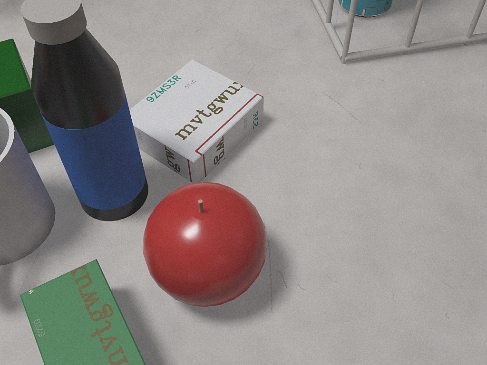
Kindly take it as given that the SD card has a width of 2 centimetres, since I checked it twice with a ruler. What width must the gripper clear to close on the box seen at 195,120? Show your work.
Distance: about 42.6 cm
Edge pixels: (153, 157), (232, 80)
Size in the image = sqrt((232 - 153)^2 + (157 - 80)^2) = 110 px
Focal length: about 540 px
True size = distance * size in the image / focal length = 42.6 * 110 / 540 = 8.7 cm
